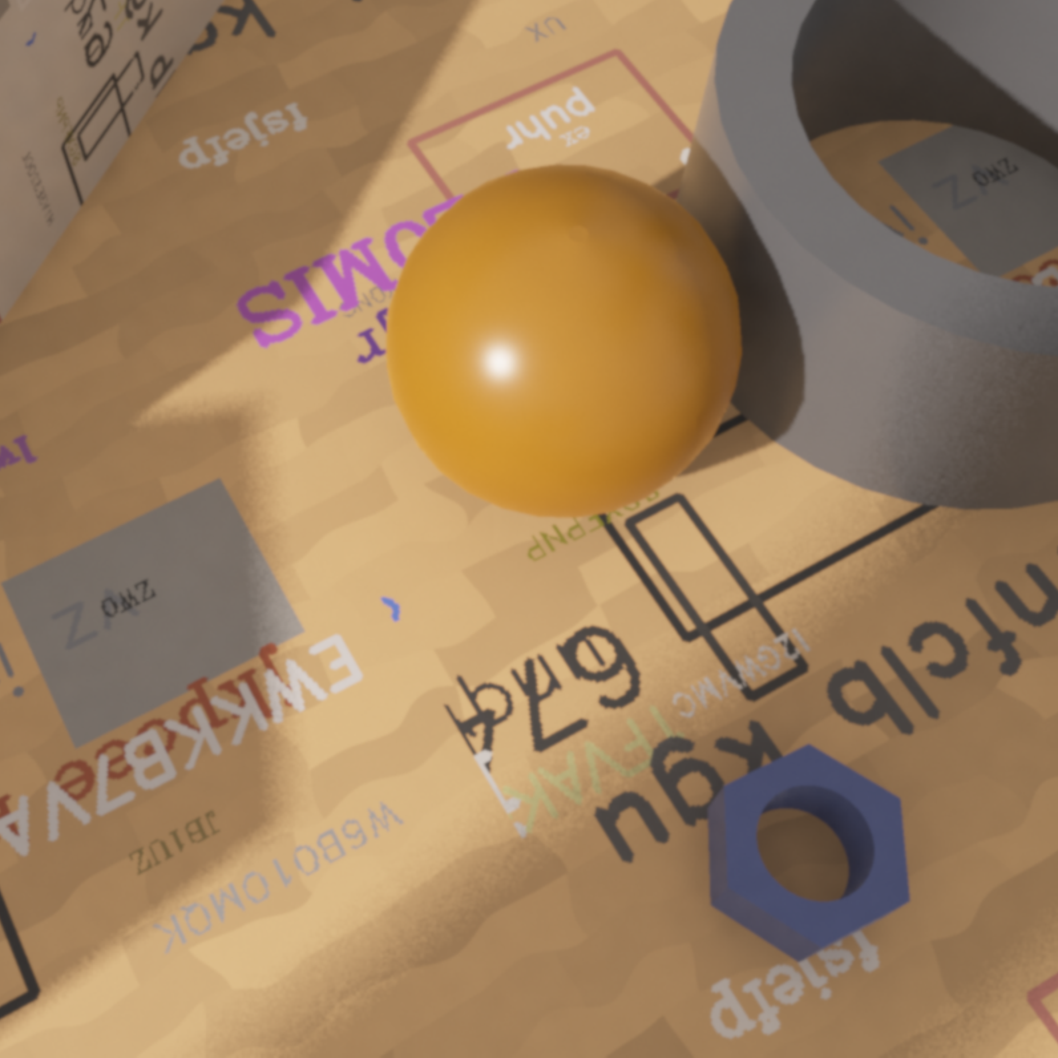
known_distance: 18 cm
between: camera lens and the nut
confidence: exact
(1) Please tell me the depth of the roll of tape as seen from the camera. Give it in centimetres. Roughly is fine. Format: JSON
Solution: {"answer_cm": 18}
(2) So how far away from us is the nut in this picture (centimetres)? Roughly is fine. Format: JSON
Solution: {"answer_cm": 18}
